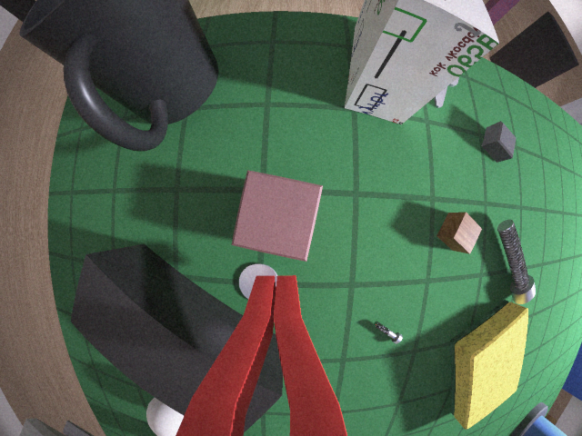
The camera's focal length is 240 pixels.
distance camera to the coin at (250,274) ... 13 cm.
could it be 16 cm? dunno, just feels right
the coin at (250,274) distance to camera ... 13 cm.
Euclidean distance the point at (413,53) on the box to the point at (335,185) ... 9 cm.
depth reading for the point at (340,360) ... 14 cm.
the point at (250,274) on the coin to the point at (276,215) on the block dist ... 5 cm.
